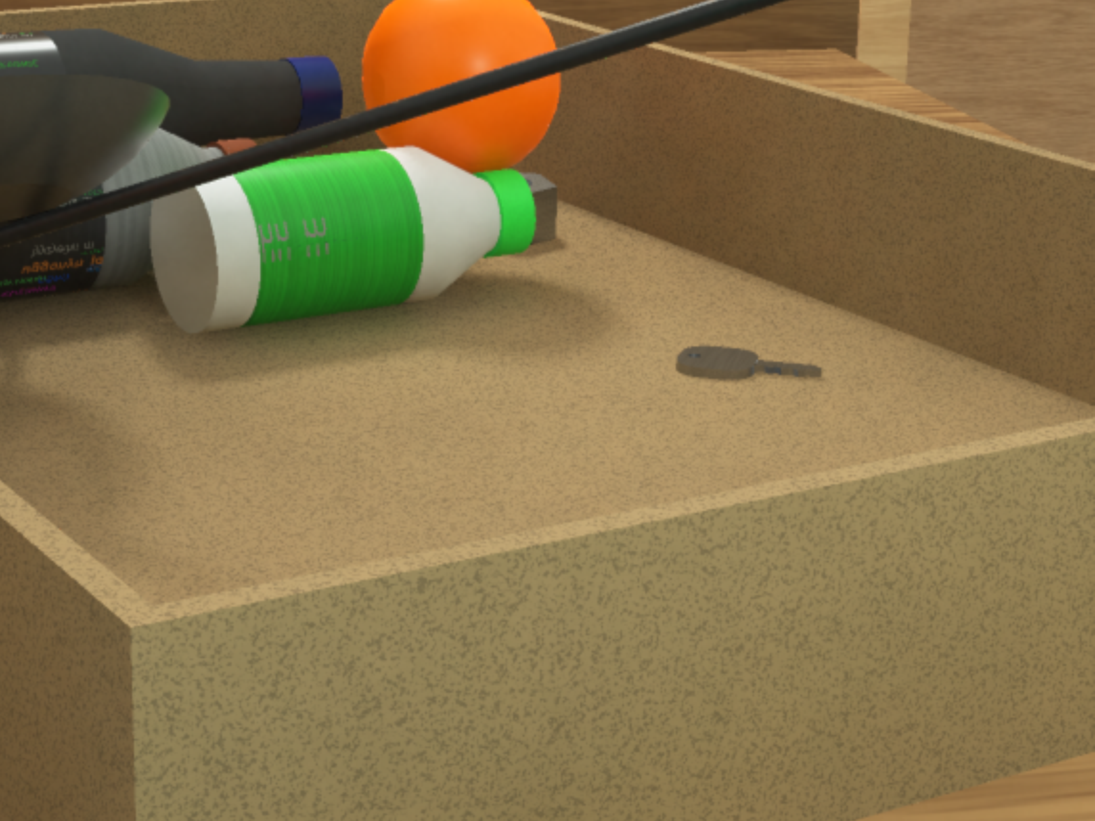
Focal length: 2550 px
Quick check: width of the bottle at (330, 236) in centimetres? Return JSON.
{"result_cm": 5.1}
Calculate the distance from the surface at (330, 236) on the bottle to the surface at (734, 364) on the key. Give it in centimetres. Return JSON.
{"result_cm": 13.8}
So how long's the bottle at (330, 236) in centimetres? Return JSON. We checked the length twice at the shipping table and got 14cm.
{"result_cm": 14}
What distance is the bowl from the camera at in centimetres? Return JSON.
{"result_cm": 75.4}
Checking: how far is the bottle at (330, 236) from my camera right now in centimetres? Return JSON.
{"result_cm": 87.6}
